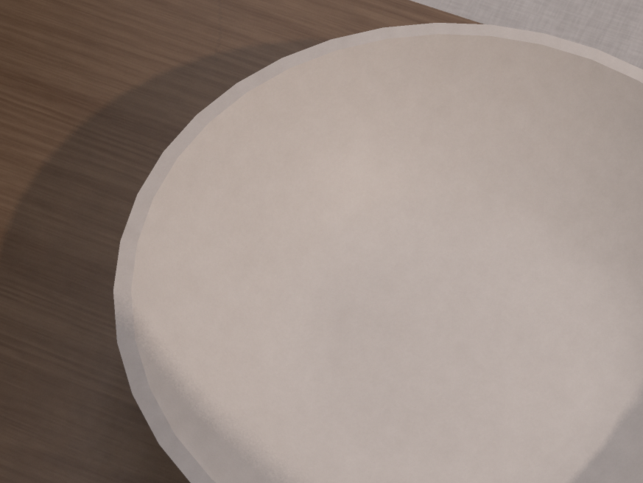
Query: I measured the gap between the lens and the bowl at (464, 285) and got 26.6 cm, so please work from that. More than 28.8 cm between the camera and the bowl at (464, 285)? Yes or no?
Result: No
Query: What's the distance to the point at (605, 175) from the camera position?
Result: 26.7 cm from the camera.
